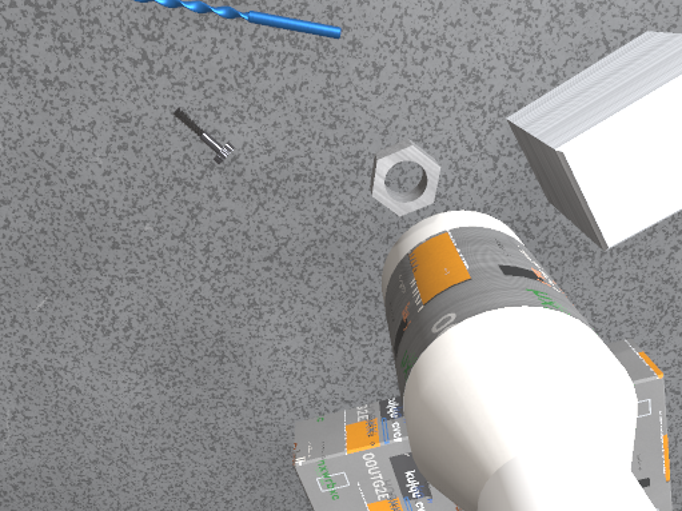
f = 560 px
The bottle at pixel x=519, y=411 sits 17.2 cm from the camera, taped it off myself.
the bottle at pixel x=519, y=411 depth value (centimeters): 17.2
